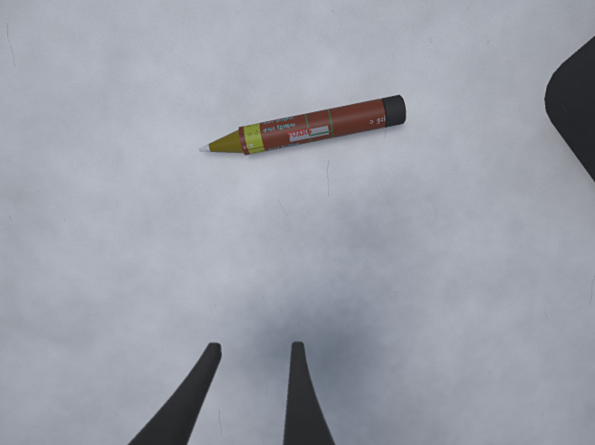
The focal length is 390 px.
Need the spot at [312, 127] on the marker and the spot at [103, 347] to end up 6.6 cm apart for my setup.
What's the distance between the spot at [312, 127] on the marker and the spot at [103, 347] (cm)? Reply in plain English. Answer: Estimated: 22.1 cm.
